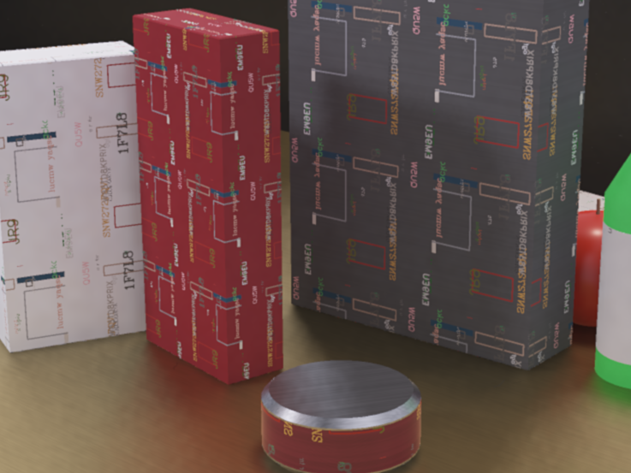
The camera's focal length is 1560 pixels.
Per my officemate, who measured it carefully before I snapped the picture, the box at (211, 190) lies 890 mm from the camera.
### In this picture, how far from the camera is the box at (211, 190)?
890 mm from the camera.

